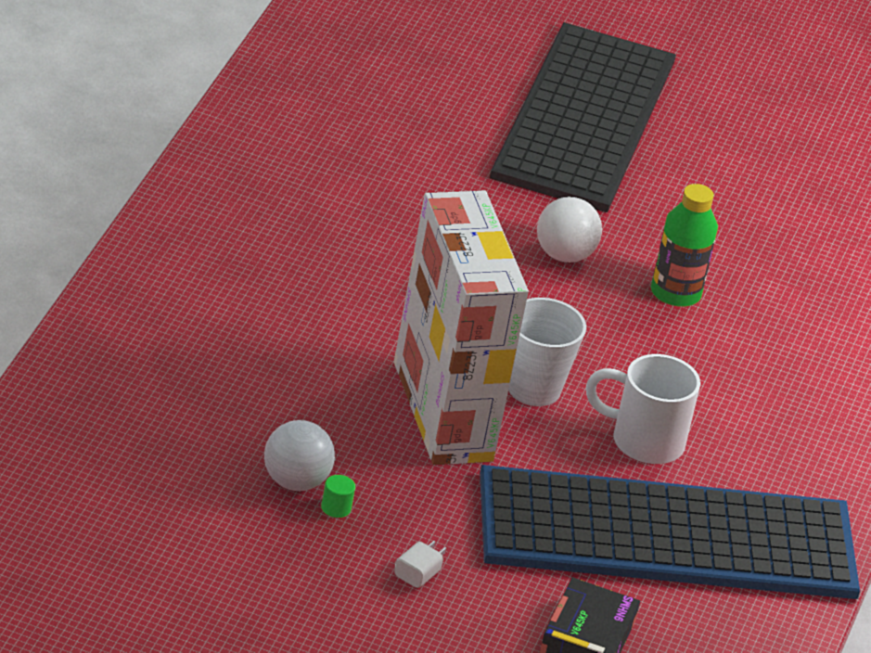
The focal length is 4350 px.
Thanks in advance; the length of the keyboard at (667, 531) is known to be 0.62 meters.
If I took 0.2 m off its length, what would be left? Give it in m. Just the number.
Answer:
0.42
